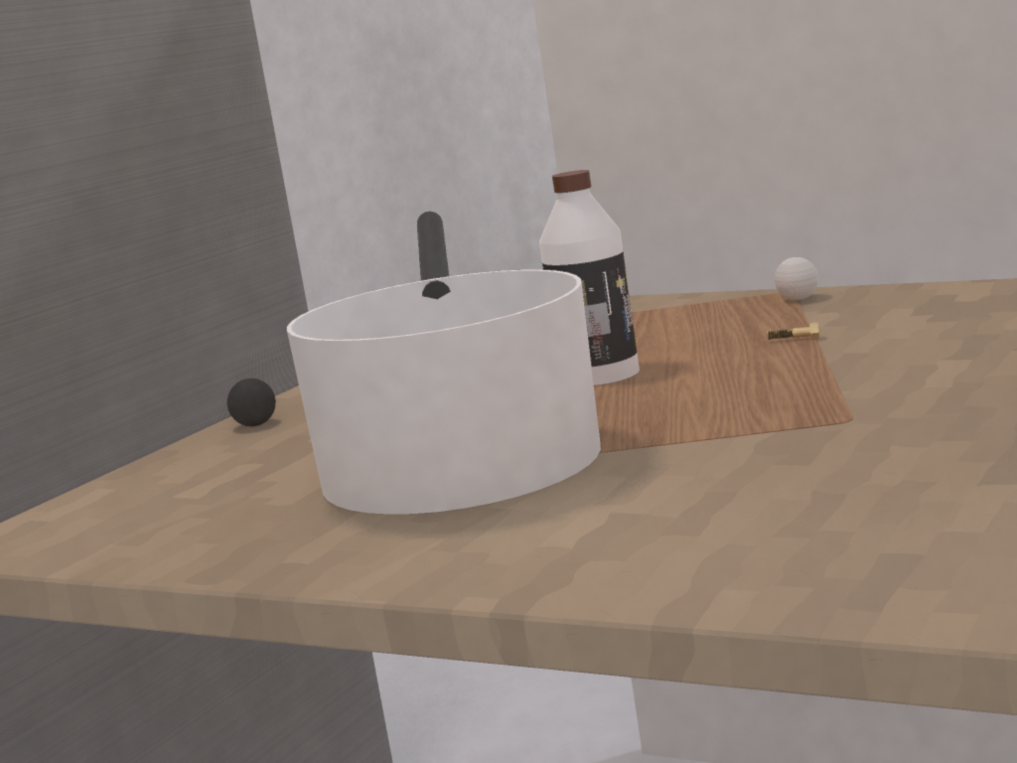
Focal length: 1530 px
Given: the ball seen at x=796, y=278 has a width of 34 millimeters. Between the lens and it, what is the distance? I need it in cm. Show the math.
Physical size = 3.4 cm (your figure)
Edges: (775, 279), (817, 279)
Apparent size = 817 − 775 = 42 px
Distance = focal length × physical size ÷ apparent size = 1530 × 3.4 ÷ 42 = 123.9 cm
